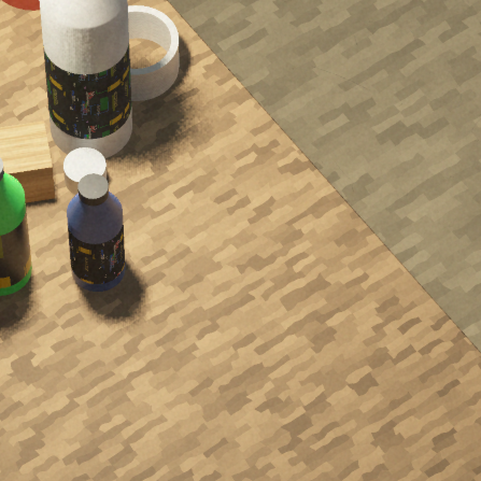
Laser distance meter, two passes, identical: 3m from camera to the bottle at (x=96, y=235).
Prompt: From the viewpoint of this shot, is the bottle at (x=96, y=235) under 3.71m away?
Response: Yes.

